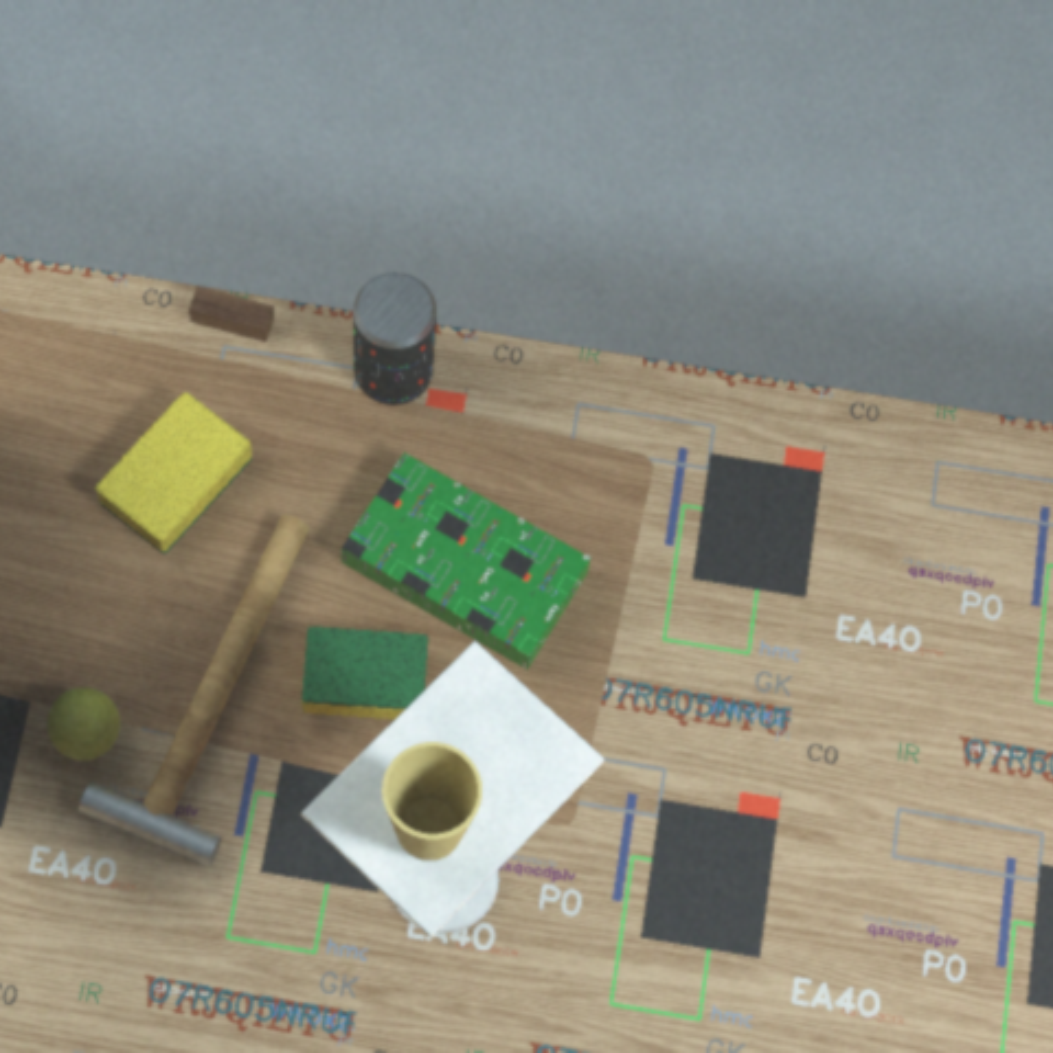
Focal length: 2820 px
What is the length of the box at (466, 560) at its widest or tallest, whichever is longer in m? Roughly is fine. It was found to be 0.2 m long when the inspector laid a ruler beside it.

0.2 m

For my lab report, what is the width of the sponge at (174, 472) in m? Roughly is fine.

0.1 m

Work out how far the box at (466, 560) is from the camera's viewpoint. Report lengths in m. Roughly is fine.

2.5 m

